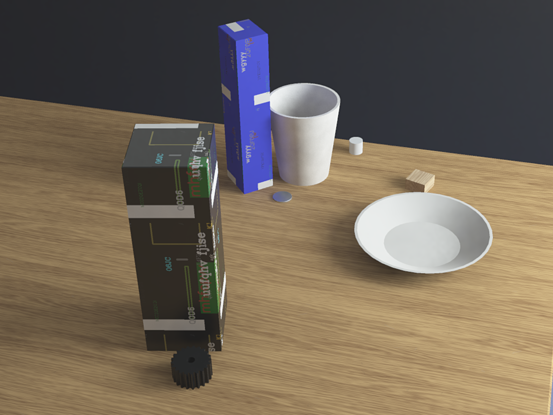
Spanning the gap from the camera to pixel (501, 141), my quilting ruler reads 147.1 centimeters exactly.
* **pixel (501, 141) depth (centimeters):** 147.1
